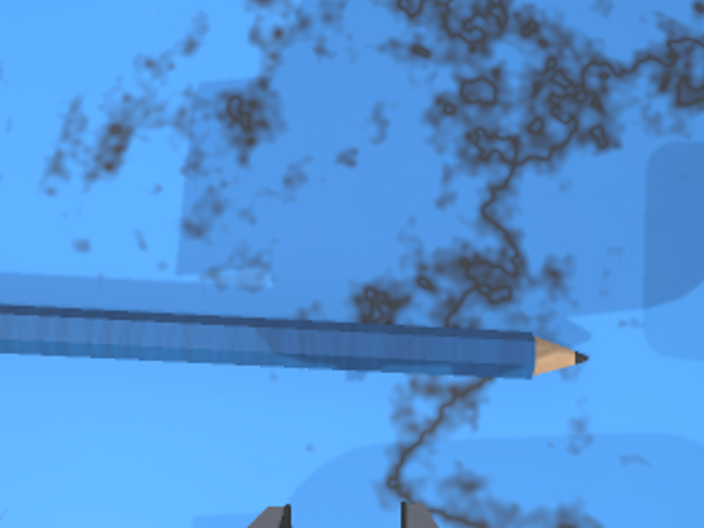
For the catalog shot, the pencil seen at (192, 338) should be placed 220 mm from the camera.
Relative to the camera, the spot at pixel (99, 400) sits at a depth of 184 mm.
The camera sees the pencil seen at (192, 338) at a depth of 178 mm.
